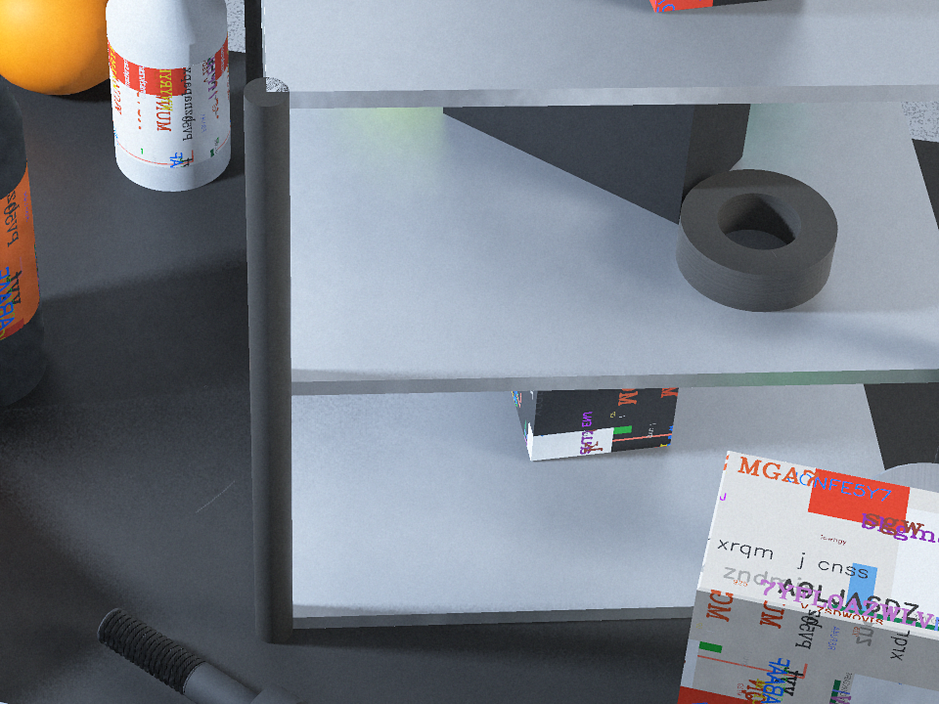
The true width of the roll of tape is 2 inches.
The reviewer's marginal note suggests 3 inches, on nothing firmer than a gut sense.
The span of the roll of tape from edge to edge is 2 inches.
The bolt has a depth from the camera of 39 inches.
